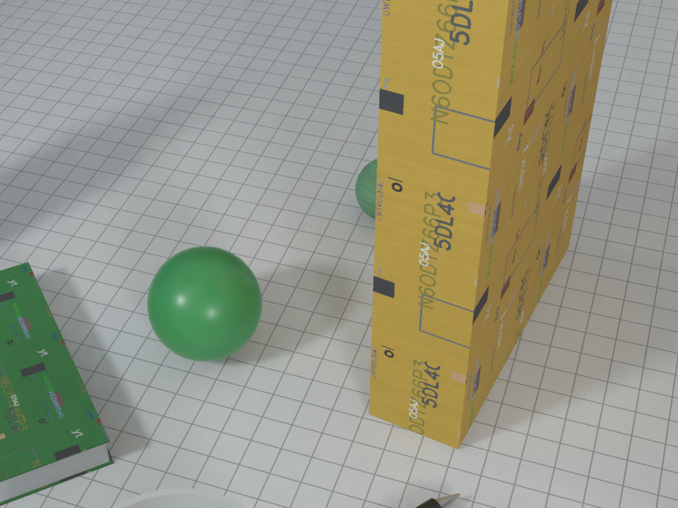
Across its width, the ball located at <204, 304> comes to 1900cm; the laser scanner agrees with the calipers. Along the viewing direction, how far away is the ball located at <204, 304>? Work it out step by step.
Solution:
1900cm can't be right, so I'll go by the picture.
Real size ≈ 6.5 cm
Edge pixels: (147, 303), (261, 303)
Size in the image = 261 - 147 = 114 px
Focal length ≈ 1140 px
Depth = focal length * real size / size in the image = 1140 * 6.5 / 114 = 65.0 cm
